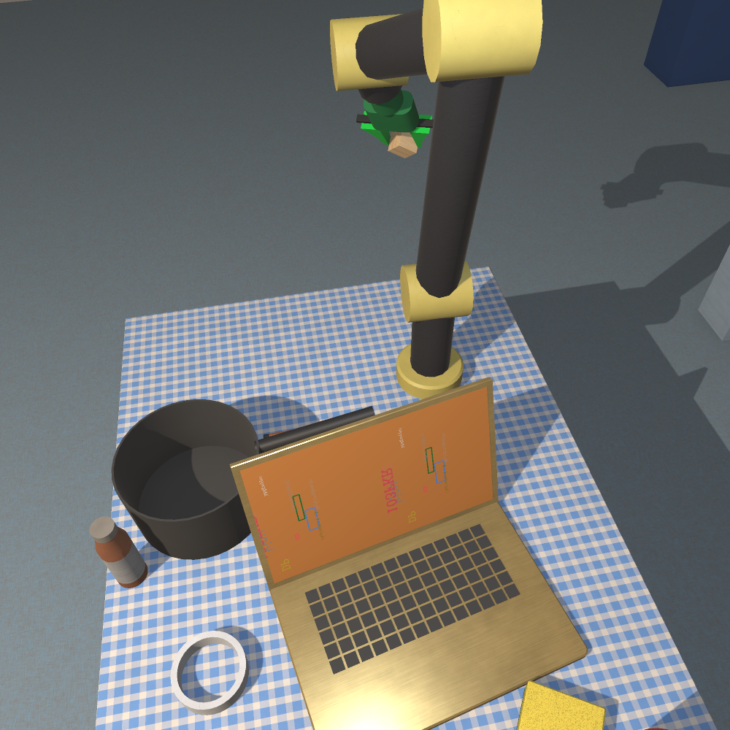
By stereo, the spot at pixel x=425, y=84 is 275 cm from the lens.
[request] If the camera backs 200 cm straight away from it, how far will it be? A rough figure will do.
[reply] 475 cm.
